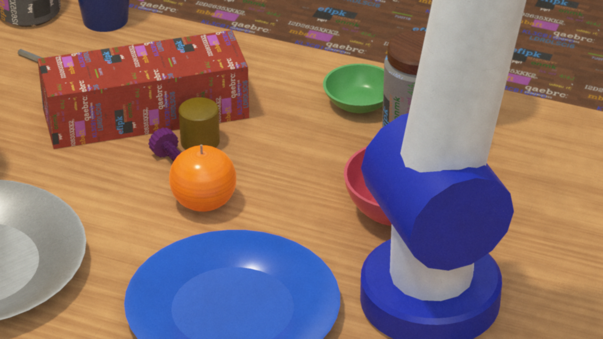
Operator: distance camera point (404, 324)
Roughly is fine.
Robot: ~1.6 metres
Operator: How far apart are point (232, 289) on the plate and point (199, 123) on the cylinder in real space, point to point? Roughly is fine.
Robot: ~0.2 metres
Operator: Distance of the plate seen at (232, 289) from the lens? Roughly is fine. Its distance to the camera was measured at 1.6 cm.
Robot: I think there's been a mix-up: it looks like 1.6 metres, not 1.6 cm.
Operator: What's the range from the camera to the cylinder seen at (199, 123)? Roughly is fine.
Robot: ~1.8 metres
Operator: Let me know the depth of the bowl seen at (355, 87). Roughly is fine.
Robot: ~1.9 metres
